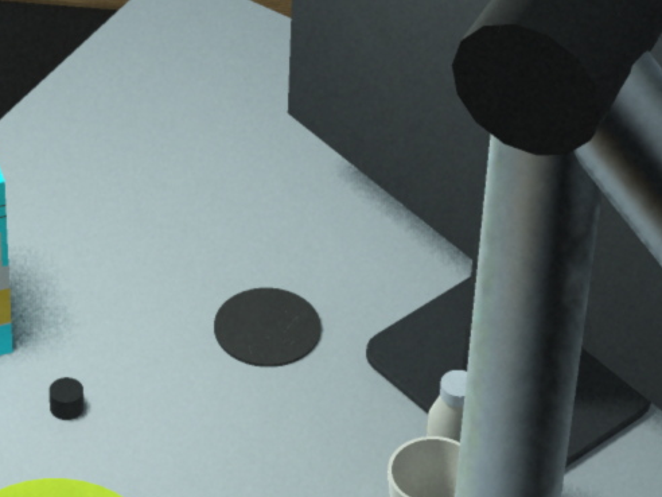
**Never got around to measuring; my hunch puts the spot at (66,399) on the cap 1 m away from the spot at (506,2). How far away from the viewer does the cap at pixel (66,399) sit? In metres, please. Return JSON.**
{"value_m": 2.86}

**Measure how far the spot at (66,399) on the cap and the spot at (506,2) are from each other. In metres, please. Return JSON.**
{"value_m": 0.95}

